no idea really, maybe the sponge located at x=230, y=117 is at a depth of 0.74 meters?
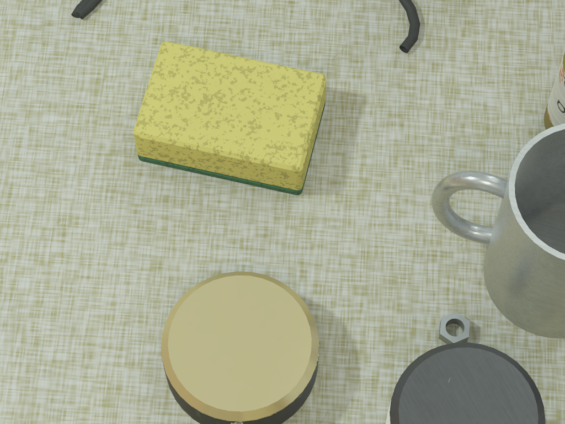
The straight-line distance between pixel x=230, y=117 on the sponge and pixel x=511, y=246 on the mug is 0.184 meters.
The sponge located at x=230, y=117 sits 0.86 meters from the camera.
